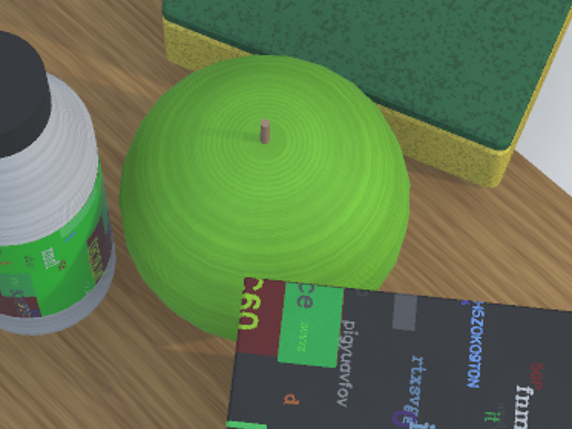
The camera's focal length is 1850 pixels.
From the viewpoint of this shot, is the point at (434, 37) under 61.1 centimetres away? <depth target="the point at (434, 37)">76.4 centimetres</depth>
no
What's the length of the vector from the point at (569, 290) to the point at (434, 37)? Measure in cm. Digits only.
11.8
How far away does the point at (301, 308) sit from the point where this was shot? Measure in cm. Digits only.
63.5
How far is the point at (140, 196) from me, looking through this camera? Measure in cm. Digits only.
69.4
